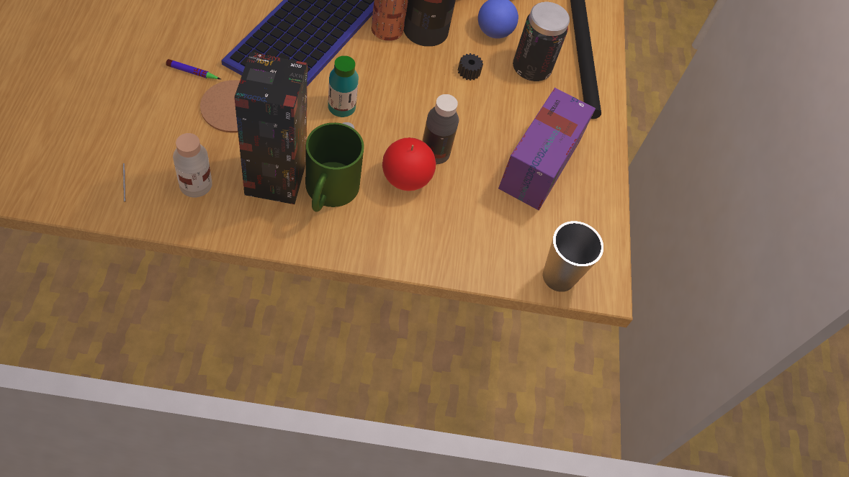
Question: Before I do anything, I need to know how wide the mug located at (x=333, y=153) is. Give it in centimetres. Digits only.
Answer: 7.4

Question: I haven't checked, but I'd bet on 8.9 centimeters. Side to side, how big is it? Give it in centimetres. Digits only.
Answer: 7.4

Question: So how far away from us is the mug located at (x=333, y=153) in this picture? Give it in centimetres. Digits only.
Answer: 118.2

